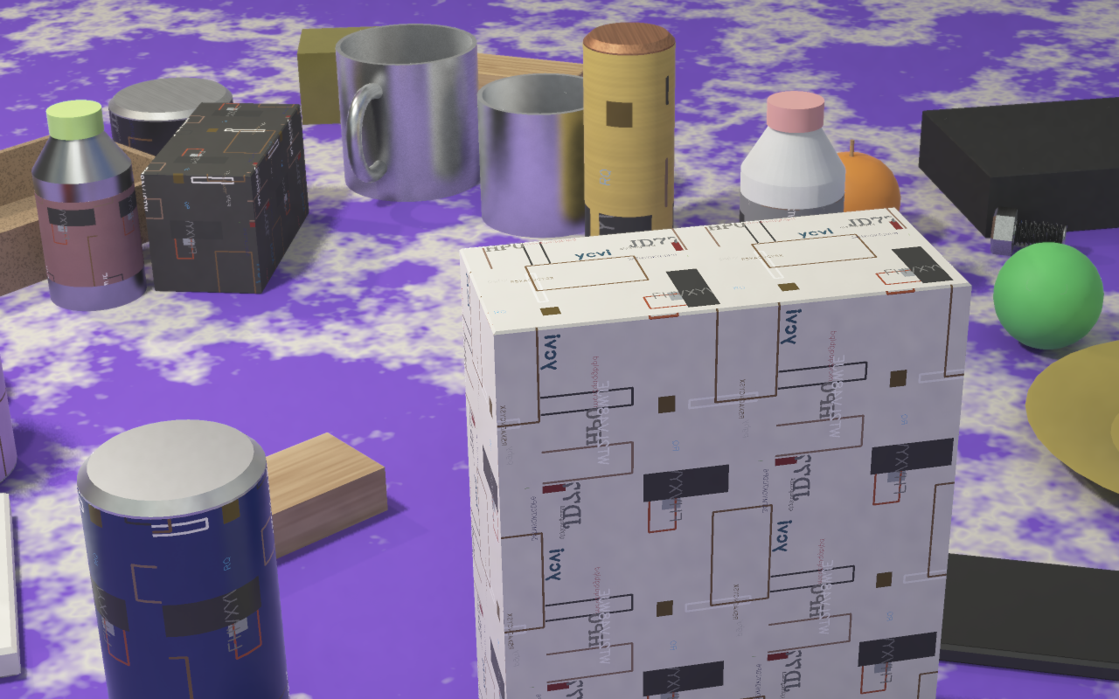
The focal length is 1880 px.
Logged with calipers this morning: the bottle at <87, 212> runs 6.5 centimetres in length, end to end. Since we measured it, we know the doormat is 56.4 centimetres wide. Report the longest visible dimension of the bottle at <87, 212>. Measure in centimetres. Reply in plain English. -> 6.5cm end to end.
